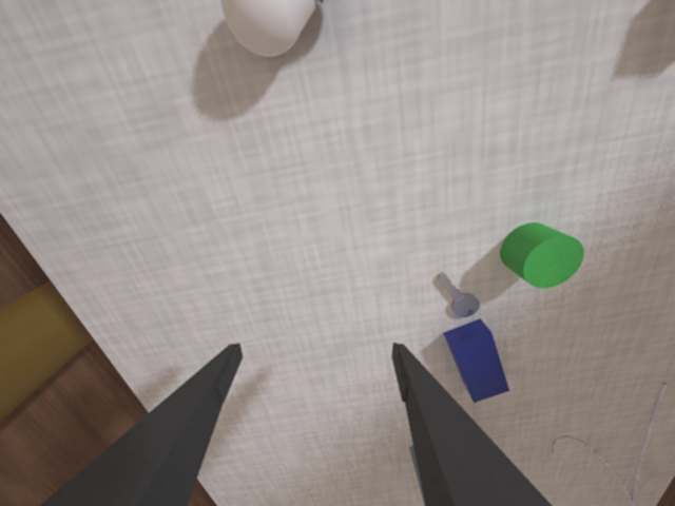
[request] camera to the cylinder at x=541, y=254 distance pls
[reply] 16.1 centimeters
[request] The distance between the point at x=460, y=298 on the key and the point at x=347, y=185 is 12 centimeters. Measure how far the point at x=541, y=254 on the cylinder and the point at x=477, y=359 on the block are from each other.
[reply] 9.7 centimeters
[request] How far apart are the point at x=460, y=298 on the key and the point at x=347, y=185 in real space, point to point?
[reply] 12 centimeters
